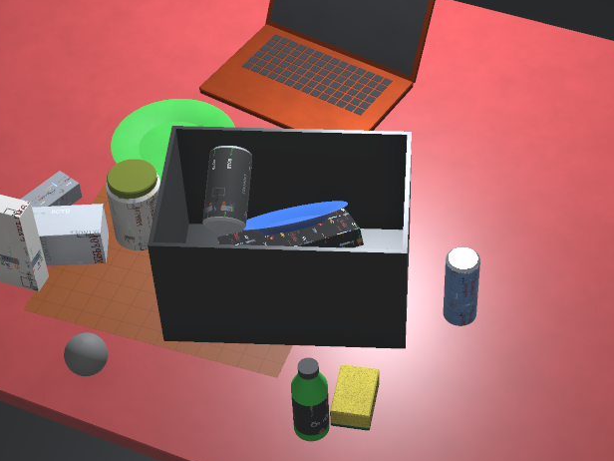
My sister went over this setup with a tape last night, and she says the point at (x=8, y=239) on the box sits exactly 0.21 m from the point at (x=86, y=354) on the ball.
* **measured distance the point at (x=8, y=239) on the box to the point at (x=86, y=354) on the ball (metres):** 0.21
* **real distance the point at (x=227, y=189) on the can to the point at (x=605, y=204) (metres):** 0.6
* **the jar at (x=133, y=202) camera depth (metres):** 2.05
